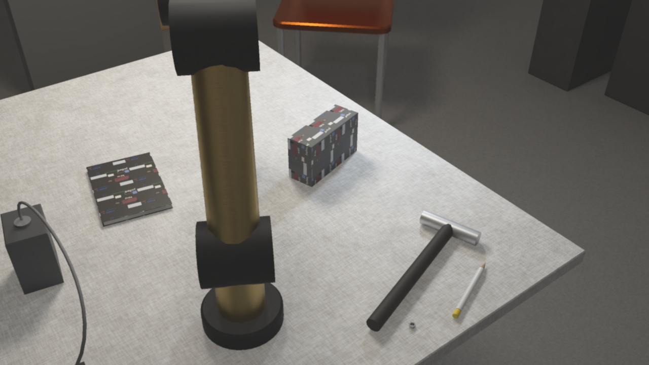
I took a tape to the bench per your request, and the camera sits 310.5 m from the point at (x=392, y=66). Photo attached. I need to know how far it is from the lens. It looks closer to 310.5 cm, so I'd double-check that 310.5 m.
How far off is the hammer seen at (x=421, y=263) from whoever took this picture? 109.5 cm
